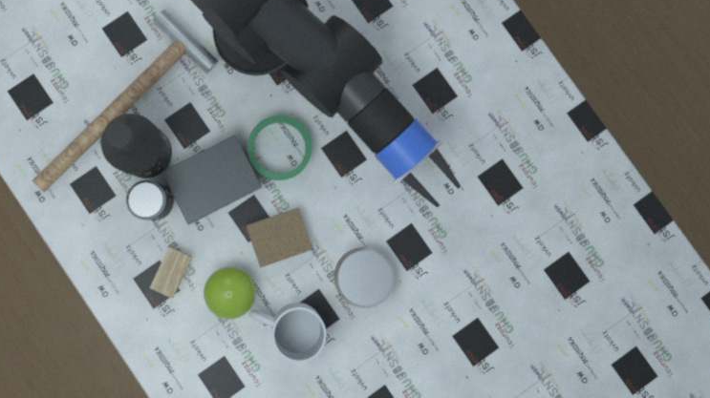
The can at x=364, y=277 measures 0.08 meters across.
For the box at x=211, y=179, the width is 0.12 meters.
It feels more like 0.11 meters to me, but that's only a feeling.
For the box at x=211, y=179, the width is 0.12 meters.
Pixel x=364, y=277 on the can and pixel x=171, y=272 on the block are 0.27 meters apart.
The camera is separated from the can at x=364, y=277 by 1.52 meters.
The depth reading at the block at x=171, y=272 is 1.52 meters.
